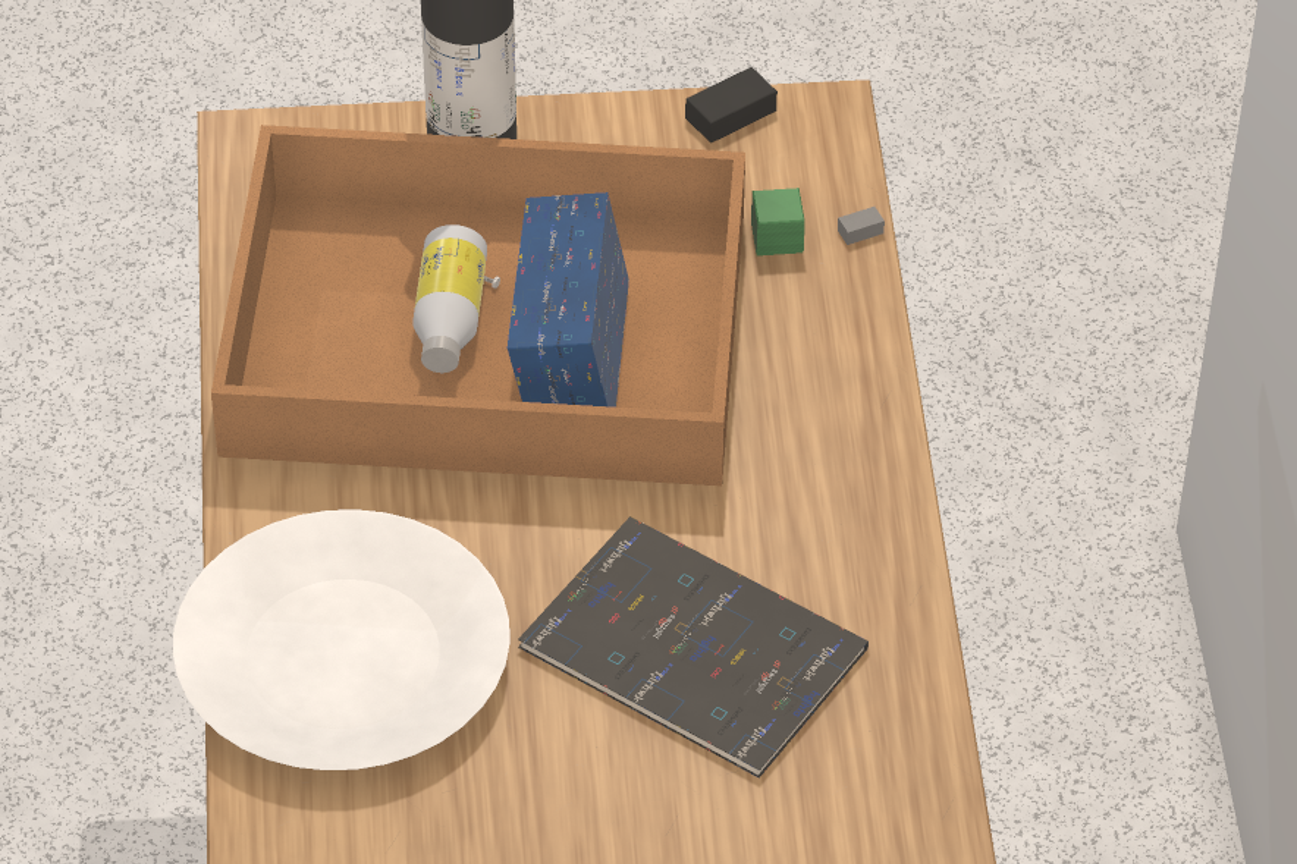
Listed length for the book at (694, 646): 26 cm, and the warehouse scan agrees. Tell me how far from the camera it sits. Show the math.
True span ≈ 26.0 cm, as given
Opposite edges: (573, 579), (815, 710)
Apparent span = √((815 - 573)² + (710 - 579)²) = 275 px
Focal length ≈ 4250 px
Depth = focal length × true span / apparent span = 4250 × 26.0 / 275 = 401.8 cm
